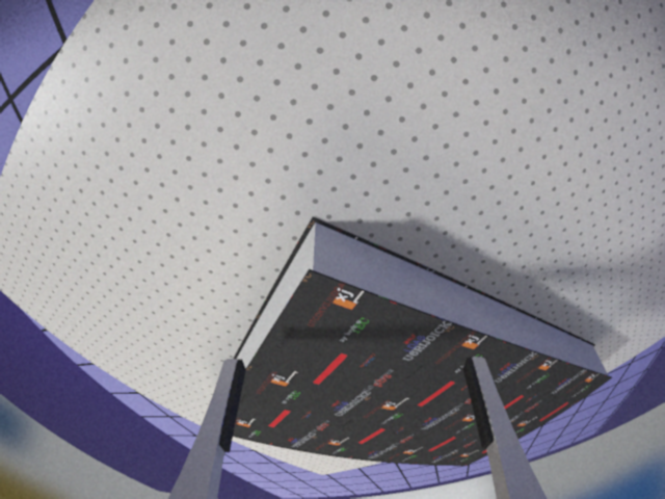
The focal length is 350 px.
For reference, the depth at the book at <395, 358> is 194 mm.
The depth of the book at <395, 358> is 194 mm.
